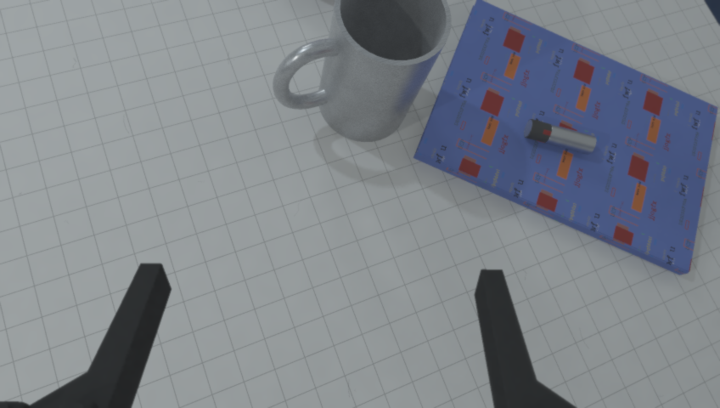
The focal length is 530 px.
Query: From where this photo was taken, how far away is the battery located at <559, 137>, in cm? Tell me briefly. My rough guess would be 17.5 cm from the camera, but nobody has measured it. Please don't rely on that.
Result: Measured from the camera, the battery located at <559, 137> is 38.3 cm away.
